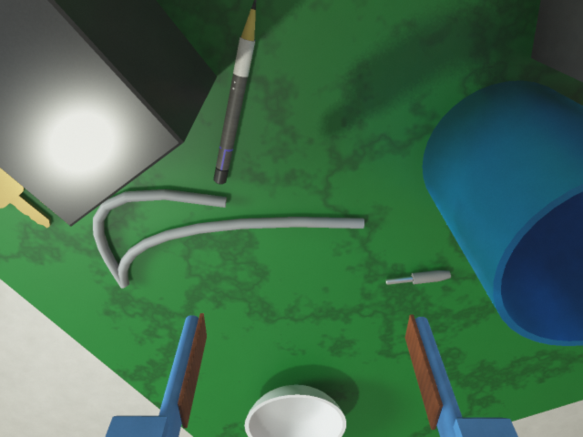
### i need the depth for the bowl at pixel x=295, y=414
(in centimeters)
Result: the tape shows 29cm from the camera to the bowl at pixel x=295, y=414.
29 centimeters

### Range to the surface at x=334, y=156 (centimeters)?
approx. 19.3 centimeters

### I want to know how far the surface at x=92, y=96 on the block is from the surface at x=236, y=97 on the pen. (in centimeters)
approx. 7.2 centimeters

